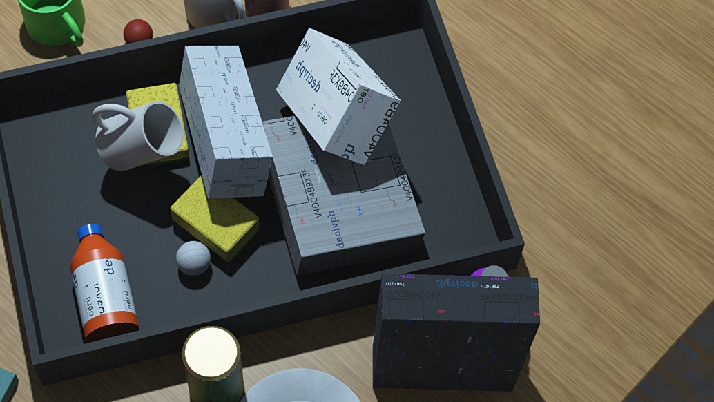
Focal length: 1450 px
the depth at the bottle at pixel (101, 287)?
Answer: 1.71 m
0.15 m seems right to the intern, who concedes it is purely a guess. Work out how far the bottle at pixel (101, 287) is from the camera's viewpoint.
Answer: 1.71 m
